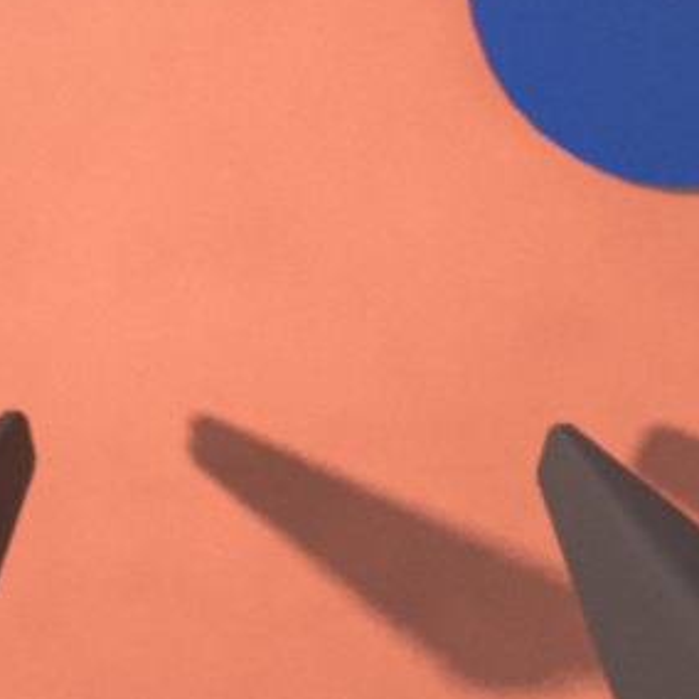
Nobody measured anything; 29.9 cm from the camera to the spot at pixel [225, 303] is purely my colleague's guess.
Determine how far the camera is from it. About 13.3 cm.
